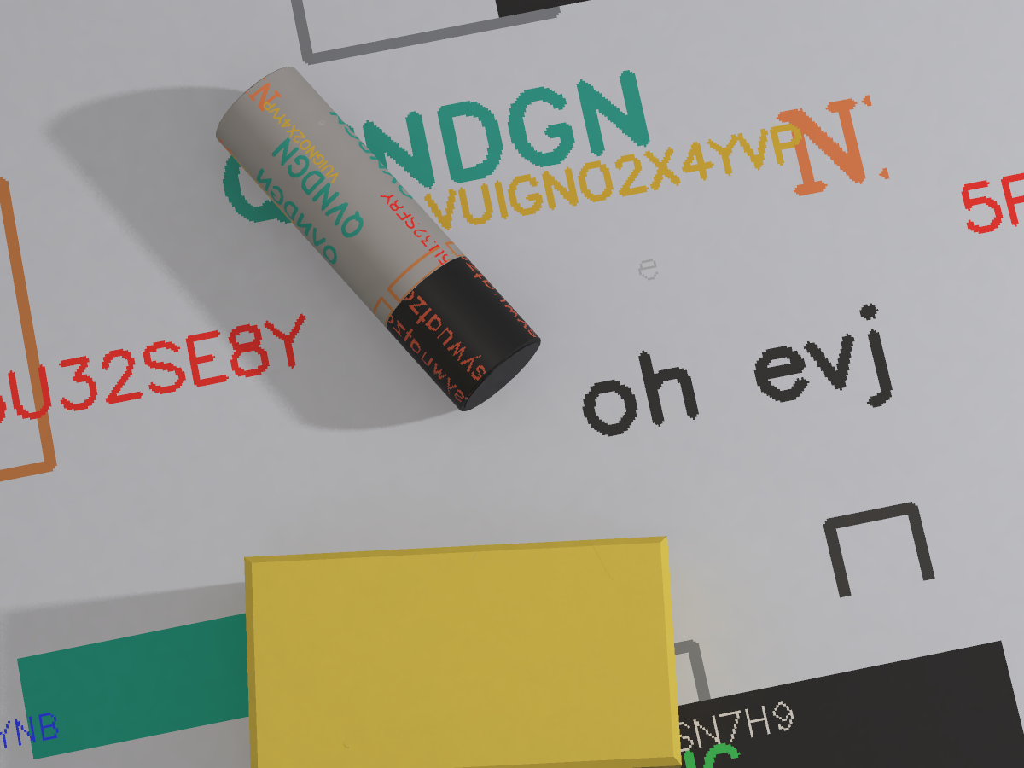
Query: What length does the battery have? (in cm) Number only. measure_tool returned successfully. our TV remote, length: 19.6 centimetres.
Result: 6.7
